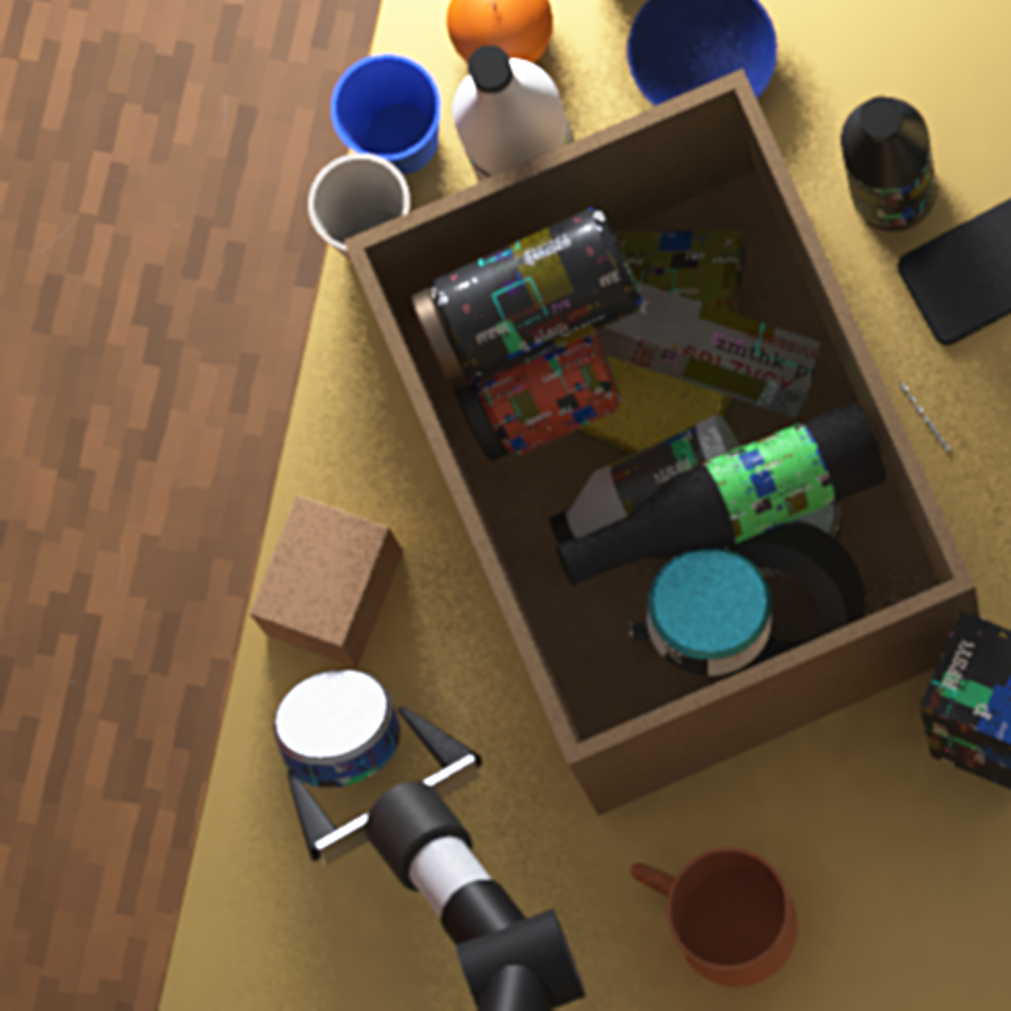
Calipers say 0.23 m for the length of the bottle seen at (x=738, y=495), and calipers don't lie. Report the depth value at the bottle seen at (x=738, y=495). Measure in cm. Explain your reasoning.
Actual size ≈ 23.0 cm (your figure)
Edges: (563, 565), (876, 439)
Size in the image = √((876 − 563)² + (565 − 439)²) = 337 px
Focal length ≈ 6000 px
Distance = focal length × actual size ÷ size in the image = 6000 × 23.0 ÷ 337 = 409.5 cm
